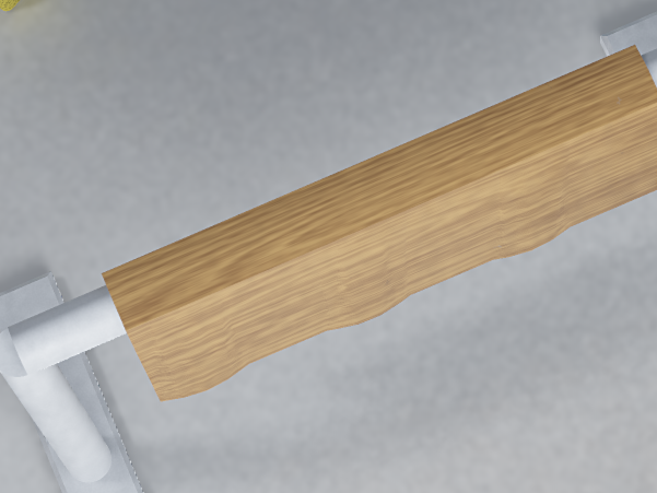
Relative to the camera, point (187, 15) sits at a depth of 1.348 metres.
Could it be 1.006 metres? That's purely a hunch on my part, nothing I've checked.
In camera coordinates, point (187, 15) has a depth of 1.348 metres.
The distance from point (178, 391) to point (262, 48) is 0.212 metres.
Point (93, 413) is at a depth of 1.291 metres.
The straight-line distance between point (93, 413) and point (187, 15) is 0.178 metres.
